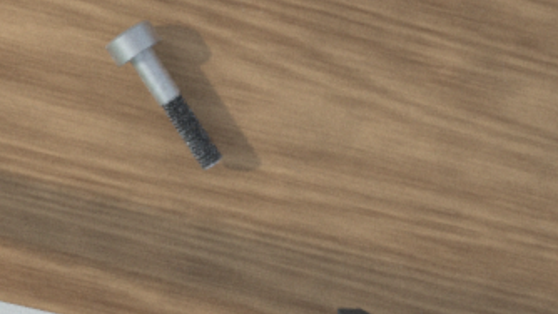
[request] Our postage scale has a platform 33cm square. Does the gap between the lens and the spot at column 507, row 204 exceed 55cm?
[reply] Nope
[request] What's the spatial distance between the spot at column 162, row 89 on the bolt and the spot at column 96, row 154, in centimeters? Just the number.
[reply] 8
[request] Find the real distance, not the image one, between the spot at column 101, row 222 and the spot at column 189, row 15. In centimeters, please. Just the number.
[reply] 18
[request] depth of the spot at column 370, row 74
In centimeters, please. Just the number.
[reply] 41
